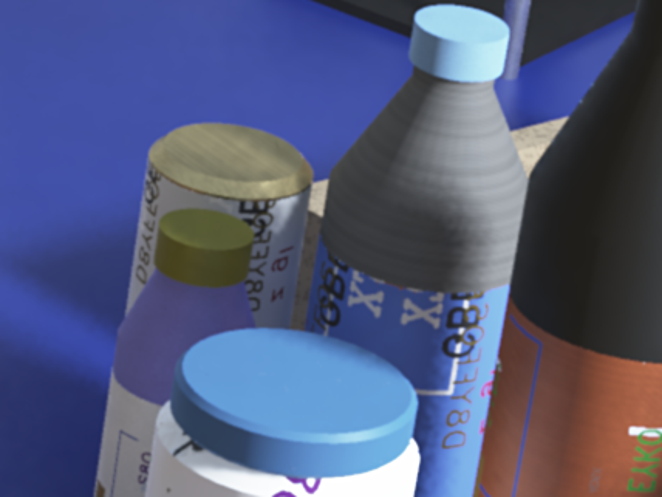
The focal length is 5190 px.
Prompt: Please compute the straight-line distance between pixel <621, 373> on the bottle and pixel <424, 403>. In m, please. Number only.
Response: 0.14

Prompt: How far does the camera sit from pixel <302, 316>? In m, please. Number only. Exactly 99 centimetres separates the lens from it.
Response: 0.99

